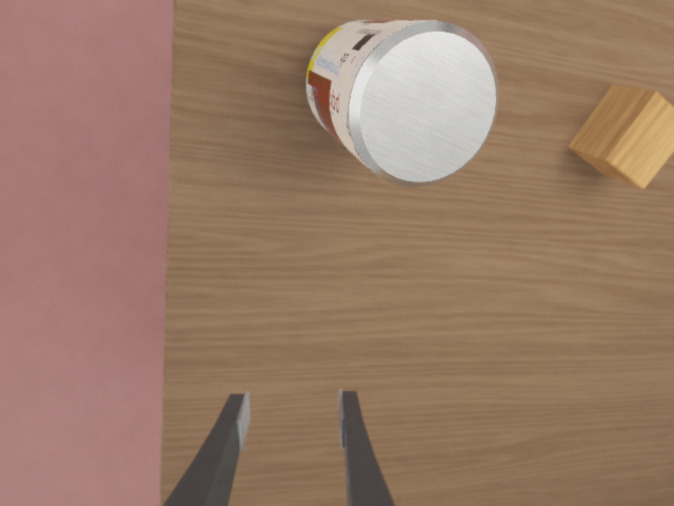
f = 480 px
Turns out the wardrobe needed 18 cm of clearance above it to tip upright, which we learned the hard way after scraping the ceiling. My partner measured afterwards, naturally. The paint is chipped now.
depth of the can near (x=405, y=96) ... 21 cm.
